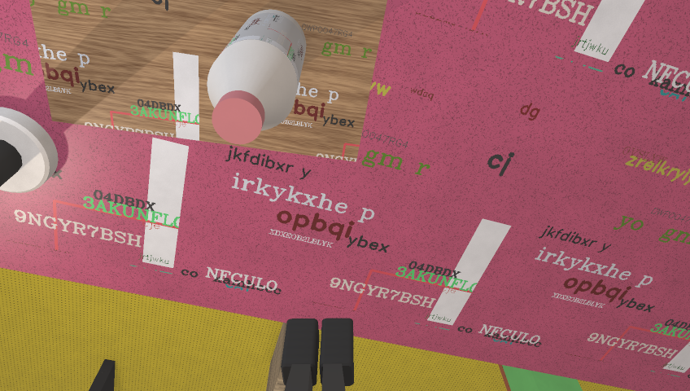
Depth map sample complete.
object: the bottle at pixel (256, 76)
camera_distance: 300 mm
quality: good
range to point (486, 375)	2131 mm.
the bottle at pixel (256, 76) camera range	300 mm.
